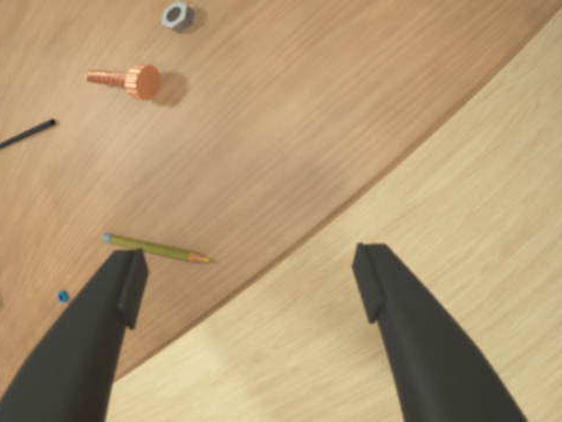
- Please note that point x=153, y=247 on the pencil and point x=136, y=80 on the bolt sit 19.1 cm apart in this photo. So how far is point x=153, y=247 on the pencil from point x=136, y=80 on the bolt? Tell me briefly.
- Straight line: 19.1 cm.
